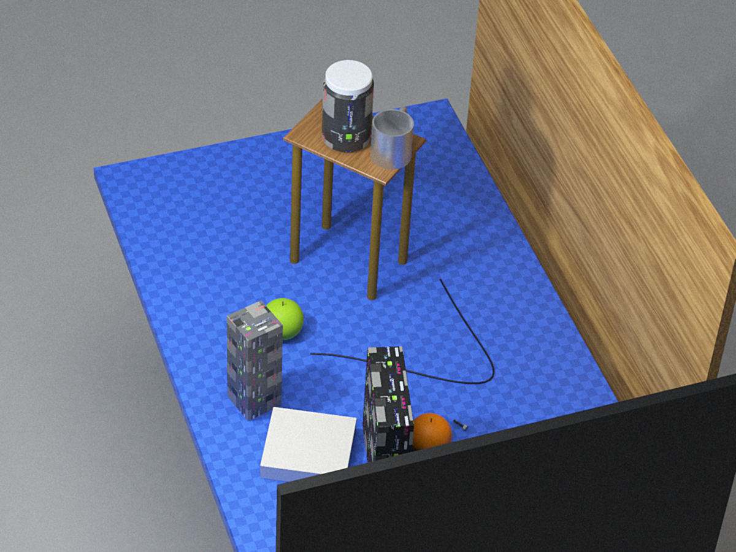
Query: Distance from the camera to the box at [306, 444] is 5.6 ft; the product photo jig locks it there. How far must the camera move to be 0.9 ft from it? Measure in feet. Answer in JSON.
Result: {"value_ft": 4.7}
